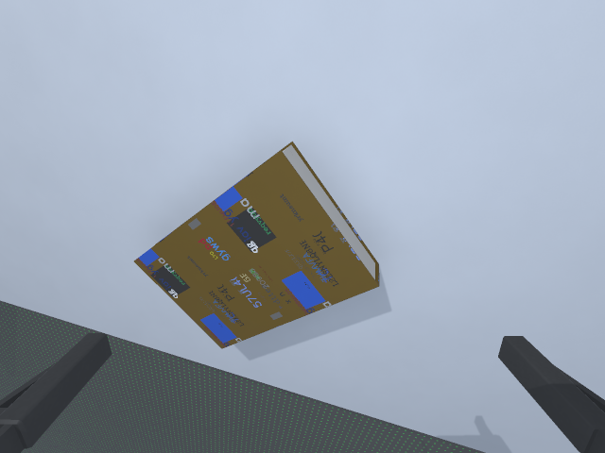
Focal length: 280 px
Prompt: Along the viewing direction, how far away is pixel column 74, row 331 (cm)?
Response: about 181.9 cm

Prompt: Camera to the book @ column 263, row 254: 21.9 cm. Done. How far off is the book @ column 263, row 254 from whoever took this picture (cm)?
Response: 21.9 cm

